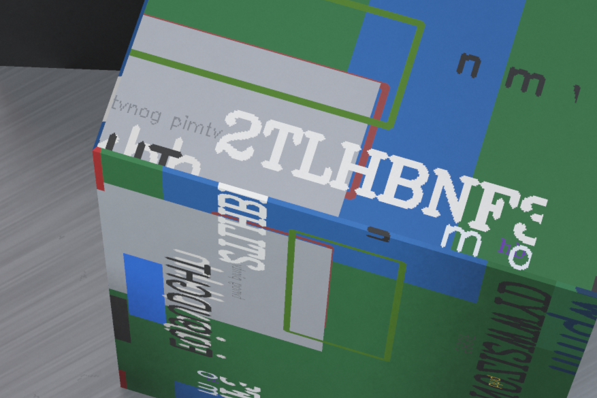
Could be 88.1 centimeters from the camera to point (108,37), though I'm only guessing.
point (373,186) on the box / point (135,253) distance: 7.3 centimeters.
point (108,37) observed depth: 73.9 centimeters.
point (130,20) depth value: 72.9 centimeters.
